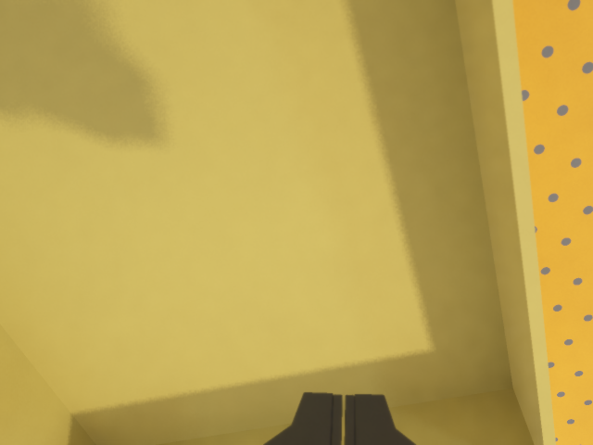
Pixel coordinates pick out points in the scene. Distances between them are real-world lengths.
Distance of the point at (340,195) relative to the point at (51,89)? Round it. Around 4 inches.
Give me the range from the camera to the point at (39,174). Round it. Around 7 inches.
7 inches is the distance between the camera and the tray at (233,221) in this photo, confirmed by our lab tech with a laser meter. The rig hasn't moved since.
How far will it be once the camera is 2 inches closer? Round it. 5 inches.
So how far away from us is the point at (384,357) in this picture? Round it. Around 8 inches.
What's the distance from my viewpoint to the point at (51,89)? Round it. Around 6 inches.
